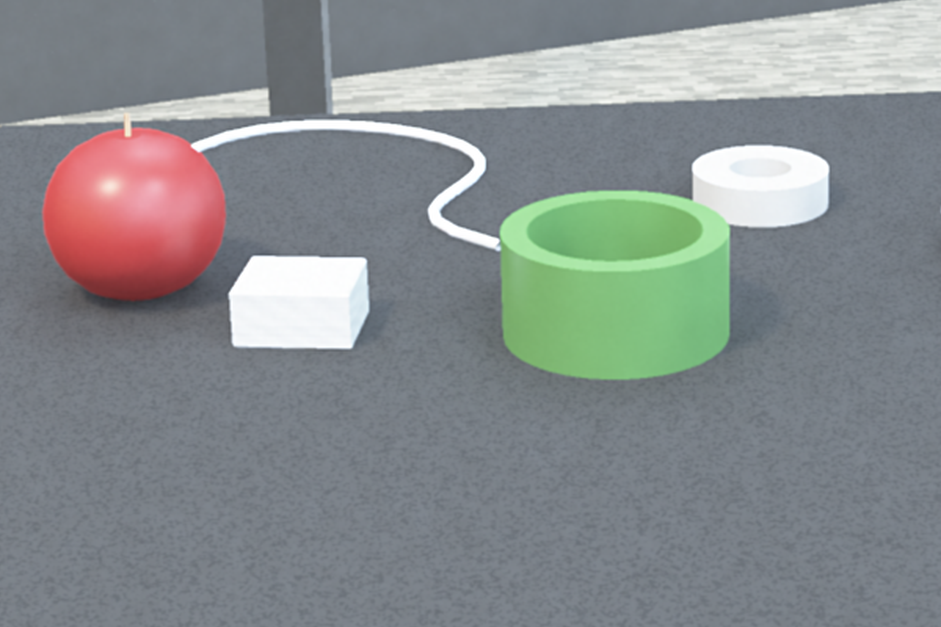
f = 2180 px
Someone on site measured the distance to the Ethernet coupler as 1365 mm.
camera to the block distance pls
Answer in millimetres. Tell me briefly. About 935 mm.
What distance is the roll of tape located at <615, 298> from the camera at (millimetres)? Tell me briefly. It's about 892 mm away.
